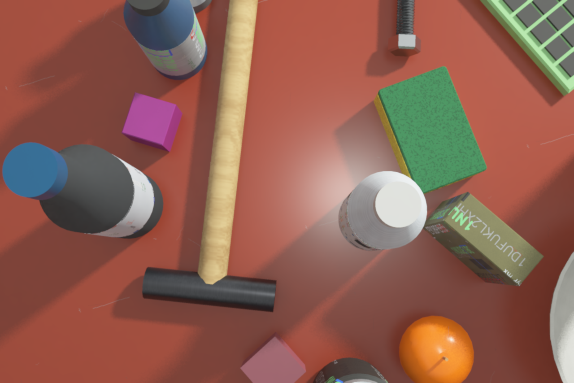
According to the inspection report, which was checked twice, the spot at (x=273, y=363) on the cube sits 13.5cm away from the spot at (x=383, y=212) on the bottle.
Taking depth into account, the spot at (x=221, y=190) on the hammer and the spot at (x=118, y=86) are 10.4cm apart.
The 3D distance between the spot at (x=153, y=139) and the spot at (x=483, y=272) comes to 22.2cm.
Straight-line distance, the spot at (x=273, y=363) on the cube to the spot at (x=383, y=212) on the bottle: 13.5cm.
